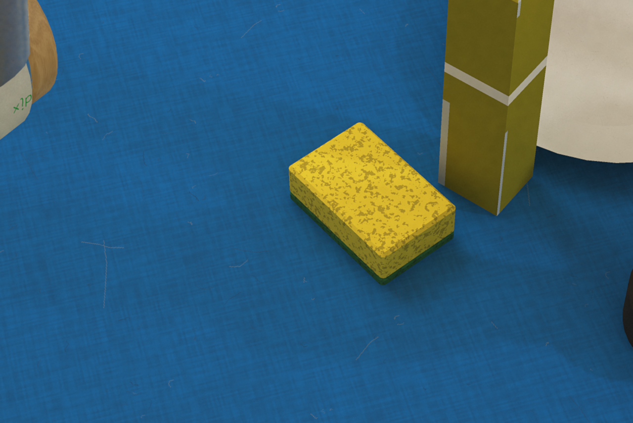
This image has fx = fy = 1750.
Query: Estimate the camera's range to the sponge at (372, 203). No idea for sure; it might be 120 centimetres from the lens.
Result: Seen from the camera, the sponge at (372, 203) lies at a depth of 102.1 centimetres.
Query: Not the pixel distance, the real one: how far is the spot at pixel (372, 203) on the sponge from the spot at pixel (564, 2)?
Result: The distance from the spot at pixel (372, 203) on the sponge to the spot at pixel (564, 2) is 23.1 centimetres.
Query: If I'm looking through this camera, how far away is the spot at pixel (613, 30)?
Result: Relative to the camera, the spot at pixel (613, 30) sits at a depth of 113.9 centimetres.
